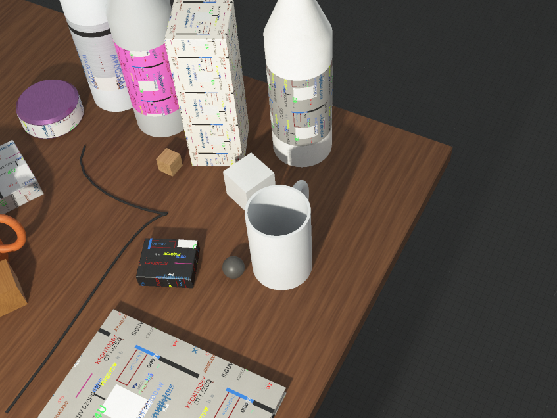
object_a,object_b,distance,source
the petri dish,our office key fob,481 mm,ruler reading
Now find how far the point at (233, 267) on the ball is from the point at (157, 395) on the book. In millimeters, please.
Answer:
~163 millimetres
